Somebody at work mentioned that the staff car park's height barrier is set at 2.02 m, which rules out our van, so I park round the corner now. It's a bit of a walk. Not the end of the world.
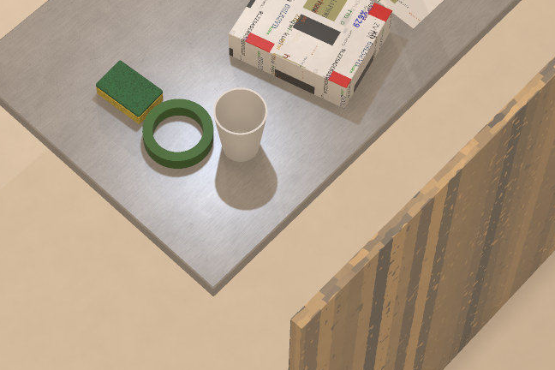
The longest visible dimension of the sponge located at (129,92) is 0.09 m.
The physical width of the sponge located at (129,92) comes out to 0.06 m.
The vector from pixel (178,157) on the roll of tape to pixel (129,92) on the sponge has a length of 0.13 m.
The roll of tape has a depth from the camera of 2.65 m.
